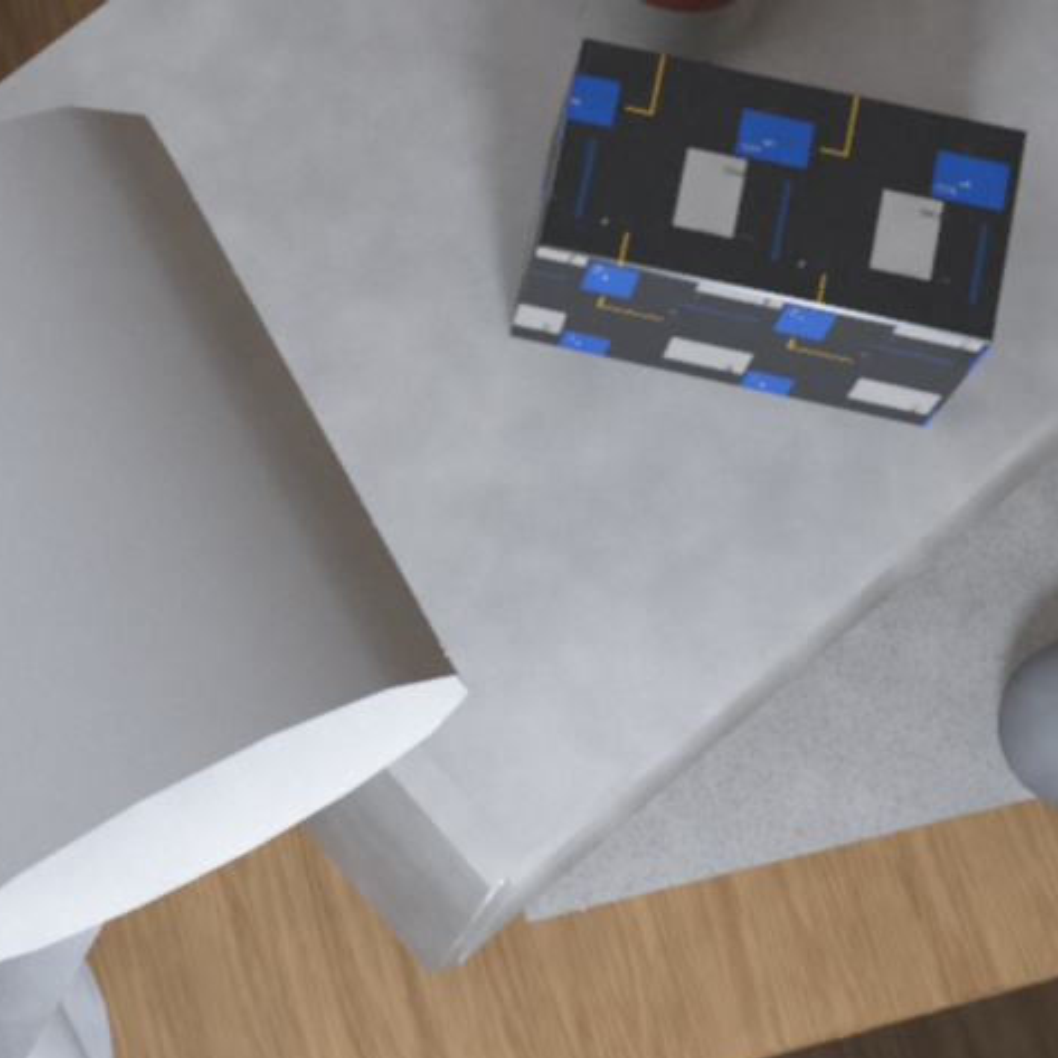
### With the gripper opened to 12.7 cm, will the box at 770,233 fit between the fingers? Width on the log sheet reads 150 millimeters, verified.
No.

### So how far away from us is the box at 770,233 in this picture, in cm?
That's 91.7 cm.

